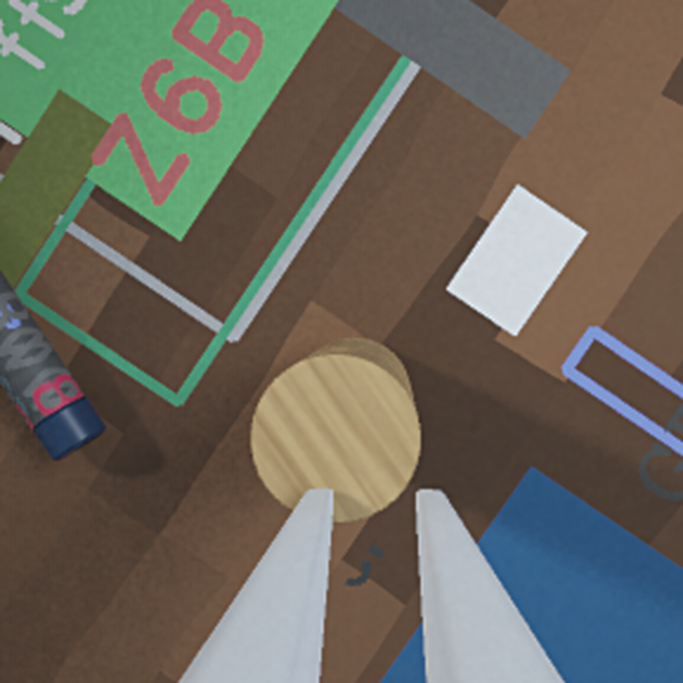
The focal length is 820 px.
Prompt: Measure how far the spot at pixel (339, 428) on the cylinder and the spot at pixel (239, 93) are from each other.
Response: Roughly 12.9cm.

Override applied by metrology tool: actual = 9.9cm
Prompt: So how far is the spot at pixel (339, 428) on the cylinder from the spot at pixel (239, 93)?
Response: 9.9cm.

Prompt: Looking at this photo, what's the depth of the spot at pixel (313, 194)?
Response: Roughly 19.2cm.

